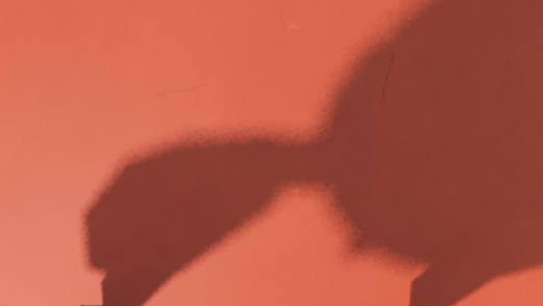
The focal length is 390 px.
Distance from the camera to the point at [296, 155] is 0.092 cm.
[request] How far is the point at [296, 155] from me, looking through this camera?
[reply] That 0.092 cm doesn't fit this picture. I'd estimate 0.092 m.
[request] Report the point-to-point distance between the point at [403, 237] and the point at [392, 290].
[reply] 0.014 m
